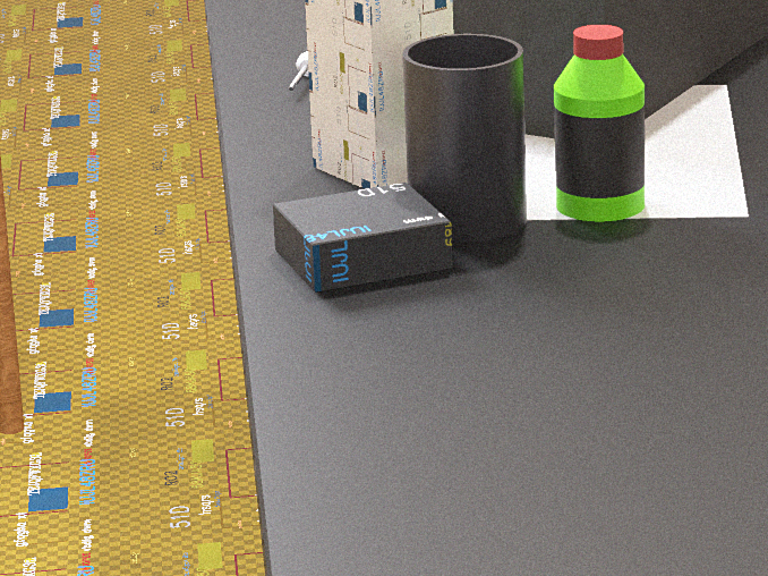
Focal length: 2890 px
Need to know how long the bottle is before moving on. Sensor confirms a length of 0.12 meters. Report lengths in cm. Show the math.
Physical size ≈ 12.0 cm (from the question)
No estimate is needed, so the answer is 12.0 cm.
